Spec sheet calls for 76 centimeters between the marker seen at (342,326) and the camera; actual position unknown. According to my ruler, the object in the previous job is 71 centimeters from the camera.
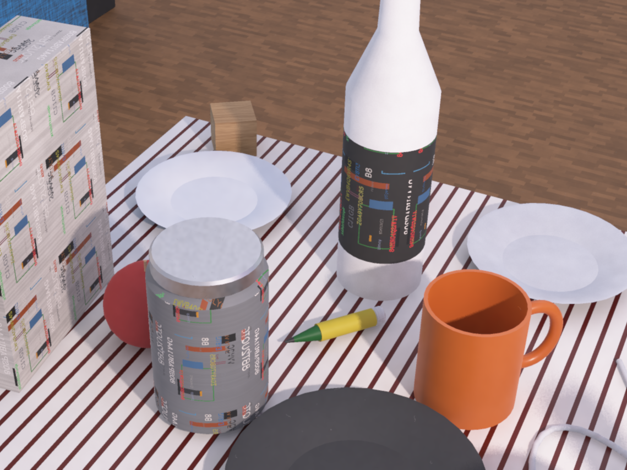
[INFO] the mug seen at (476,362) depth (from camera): 78 centimeters
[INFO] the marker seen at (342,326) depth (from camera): 89 centimeters
